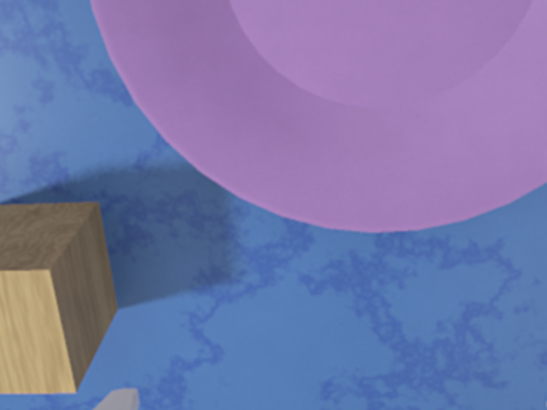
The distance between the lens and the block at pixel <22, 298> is 26 cm.
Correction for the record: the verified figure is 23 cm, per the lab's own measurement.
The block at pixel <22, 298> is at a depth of 23 cm.
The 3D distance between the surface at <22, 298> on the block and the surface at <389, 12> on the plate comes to 15 cm.
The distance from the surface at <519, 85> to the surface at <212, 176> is 10 cm.
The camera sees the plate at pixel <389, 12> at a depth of 23 cm.
